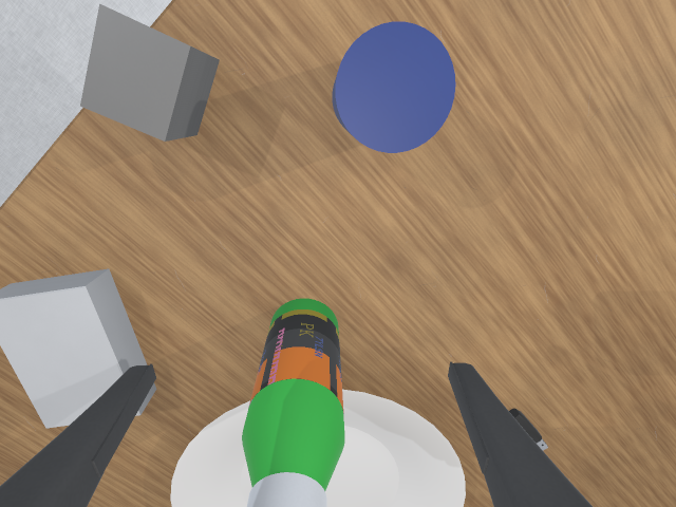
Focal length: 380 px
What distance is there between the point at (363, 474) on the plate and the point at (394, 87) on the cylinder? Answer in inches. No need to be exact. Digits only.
11
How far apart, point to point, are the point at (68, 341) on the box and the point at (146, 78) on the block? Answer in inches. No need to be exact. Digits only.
6
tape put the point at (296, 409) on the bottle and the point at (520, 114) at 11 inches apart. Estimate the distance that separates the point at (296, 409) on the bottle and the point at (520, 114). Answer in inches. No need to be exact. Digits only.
11
